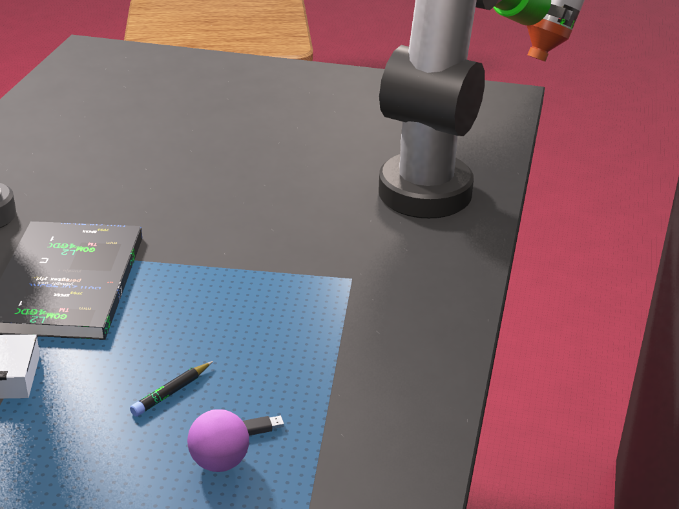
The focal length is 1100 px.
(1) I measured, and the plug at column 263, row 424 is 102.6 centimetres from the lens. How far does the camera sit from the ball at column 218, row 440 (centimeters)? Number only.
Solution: 95.4
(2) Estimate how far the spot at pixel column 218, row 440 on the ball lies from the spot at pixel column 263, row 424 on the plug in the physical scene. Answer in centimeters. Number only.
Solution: 8
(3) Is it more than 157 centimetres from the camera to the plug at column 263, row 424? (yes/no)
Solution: no
